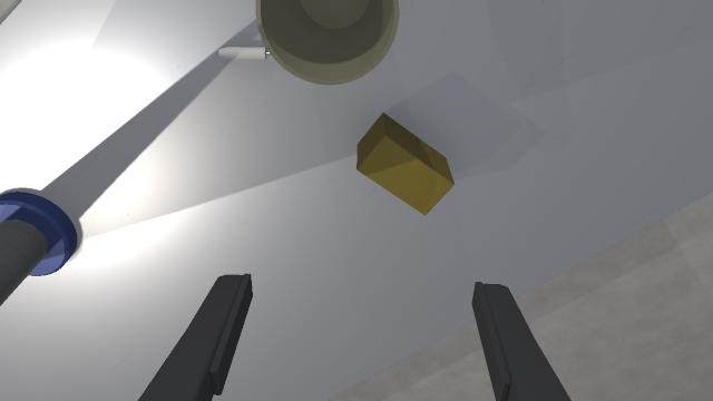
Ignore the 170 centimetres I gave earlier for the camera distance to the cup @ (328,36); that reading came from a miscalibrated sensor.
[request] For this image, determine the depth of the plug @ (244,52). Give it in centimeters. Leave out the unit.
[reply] 43.1
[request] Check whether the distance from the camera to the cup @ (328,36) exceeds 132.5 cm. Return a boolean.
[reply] False
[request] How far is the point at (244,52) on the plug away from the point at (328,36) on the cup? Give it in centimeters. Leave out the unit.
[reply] 7.3
